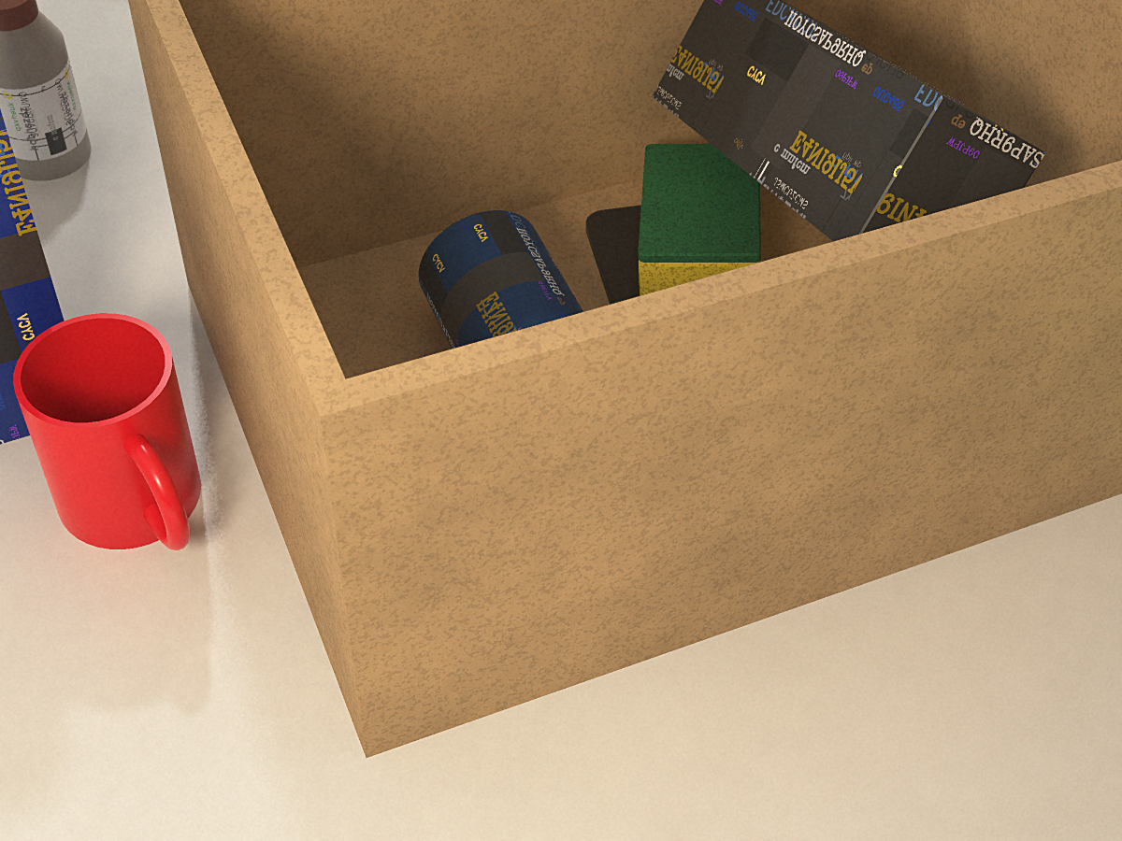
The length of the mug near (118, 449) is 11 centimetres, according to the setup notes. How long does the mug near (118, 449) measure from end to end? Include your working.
Real span = 11.0 cm (from the question)
There's nothing to calculate: the length is 11.0 cm.
